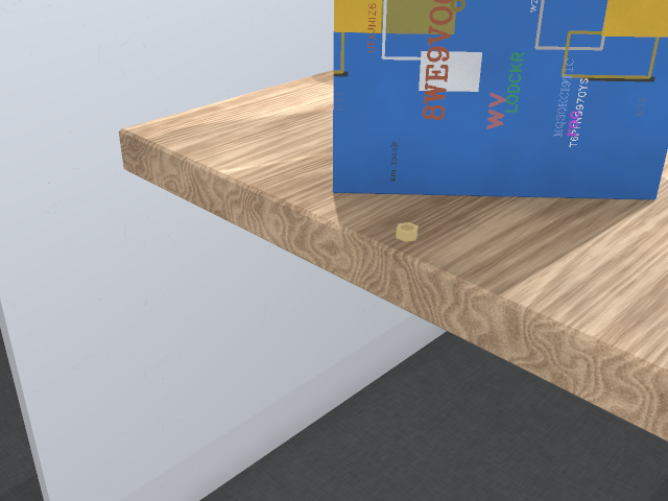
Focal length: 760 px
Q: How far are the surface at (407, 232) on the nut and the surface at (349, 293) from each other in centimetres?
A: The Euclidean distance from the surface at (407, 232) on the nut to the surface at (349, 293) measures 84.4 cm.
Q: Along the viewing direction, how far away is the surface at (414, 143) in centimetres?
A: In camera coordinates, the surface at (414, 143) has a depth of 38.8 cm.
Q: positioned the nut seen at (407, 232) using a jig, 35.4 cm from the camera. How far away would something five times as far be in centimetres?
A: It works out to 177 cm.
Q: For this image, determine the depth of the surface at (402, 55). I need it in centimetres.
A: The distance between the lens and the surface at (402, 55) is 36.6 cm.
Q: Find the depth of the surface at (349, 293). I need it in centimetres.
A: The z-distance from the camera to the surface at (349, 293) is 119.5 cm.
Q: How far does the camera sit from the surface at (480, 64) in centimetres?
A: Relative to the camera, the surface at (480, 64) sits at a depth of 36.7 cm.
